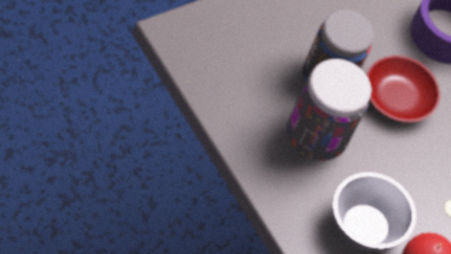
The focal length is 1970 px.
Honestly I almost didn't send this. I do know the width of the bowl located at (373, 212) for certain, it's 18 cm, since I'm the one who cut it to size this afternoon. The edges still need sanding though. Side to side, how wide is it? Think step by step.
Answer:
True size = 18.0 cm (your figure)
So the width is 18.0 cm.
